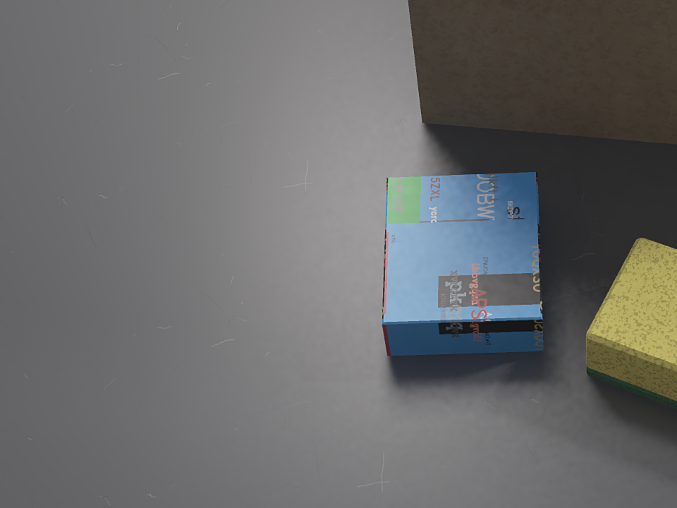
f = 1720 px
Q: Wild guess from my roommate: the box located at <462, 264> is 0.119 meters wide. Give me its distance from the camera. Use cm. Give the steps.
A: Real size ≈ 7.2 cm
Edge pixels: (384, 266), (540, 261)
Apparent size = √((540 − 384)² + (266 − 261)²) = 156 px
Depth = focal length × real size / apparent size = 1720 × 7.2 / 156 = 79.4 cm
